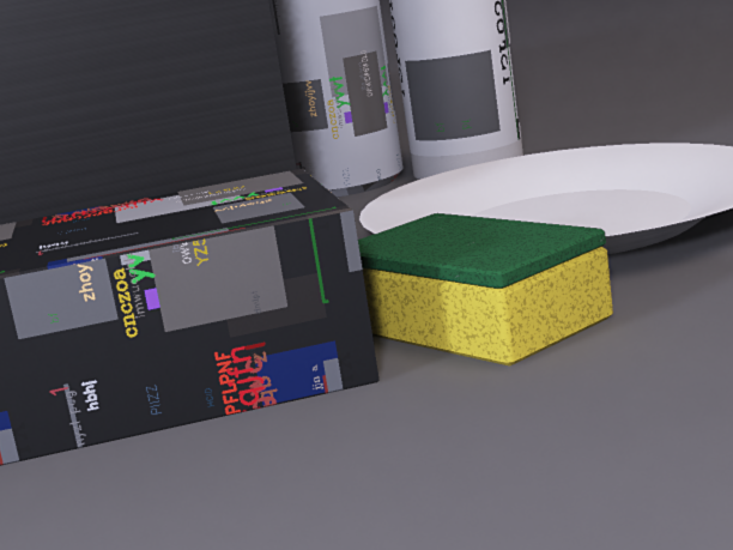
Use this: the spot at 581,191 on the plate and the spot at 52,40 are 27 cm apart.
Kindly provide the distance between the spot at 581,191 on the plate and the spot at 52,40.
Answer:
27 cm
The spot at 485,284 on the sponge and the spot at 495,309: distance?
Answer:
0.9 cm
